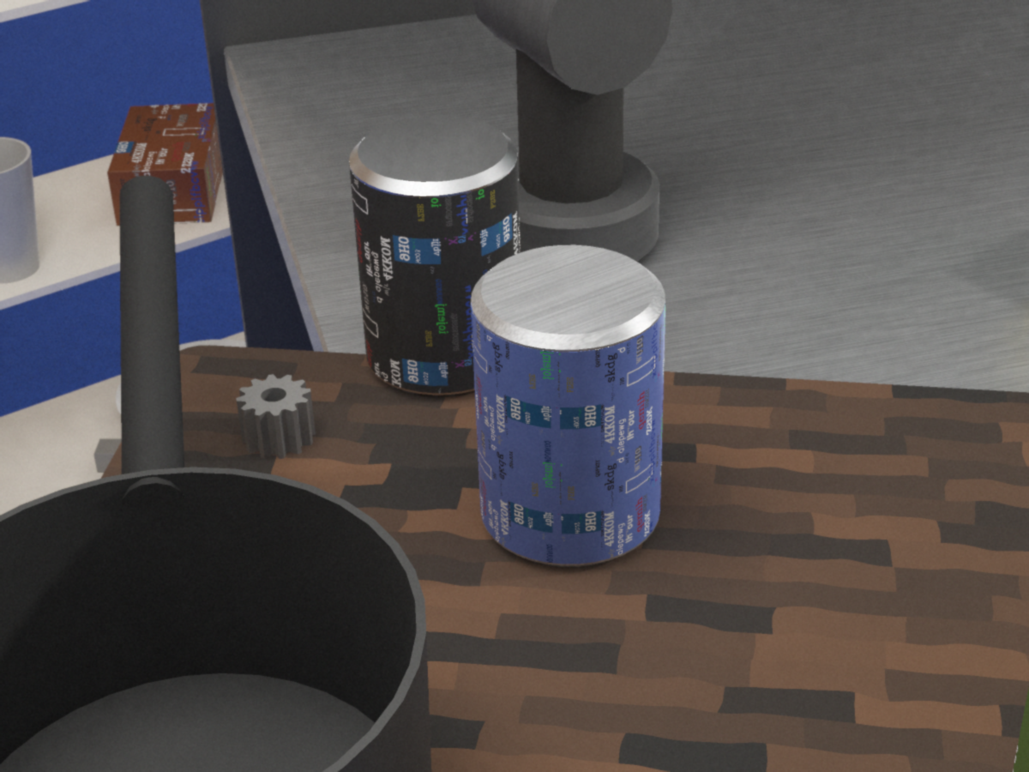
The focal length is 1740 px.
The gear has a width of 0.031 metres.
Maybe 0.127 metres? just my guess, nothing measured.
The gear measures 0.031 metres across.
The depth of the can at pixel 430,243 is 0.747 metres.
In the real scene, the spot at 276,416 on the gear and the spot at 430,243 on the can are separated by 0.099 metres, point to point.
